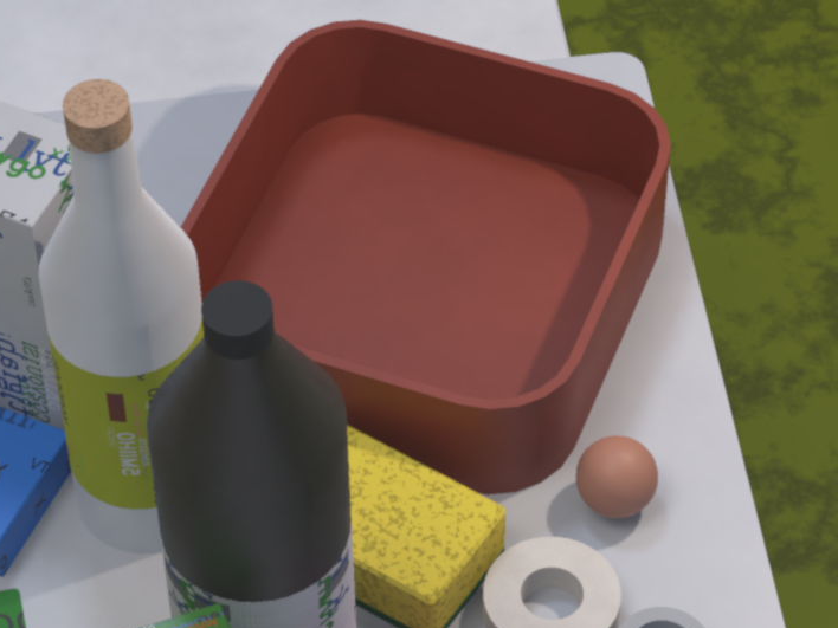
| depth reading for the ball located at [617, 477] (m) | 1.52 |
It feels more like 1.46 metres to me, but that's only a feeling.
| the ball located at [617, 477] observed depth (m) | 1.52 |
